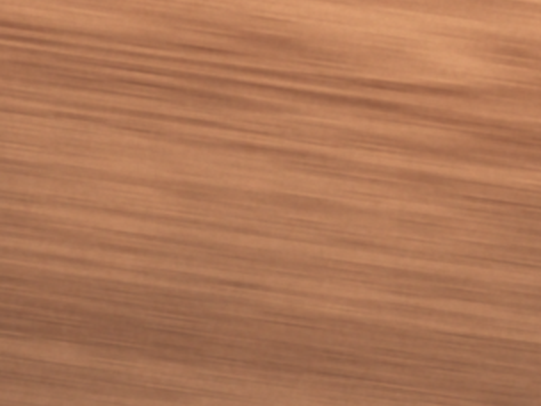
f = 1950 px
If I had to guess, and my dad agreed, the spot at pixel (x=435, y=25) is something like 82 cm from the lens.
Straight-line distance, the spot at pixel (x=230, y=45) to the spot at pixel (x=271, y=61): 1.4 cm.
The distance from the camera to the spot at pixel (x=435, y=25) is 62.4 cm.
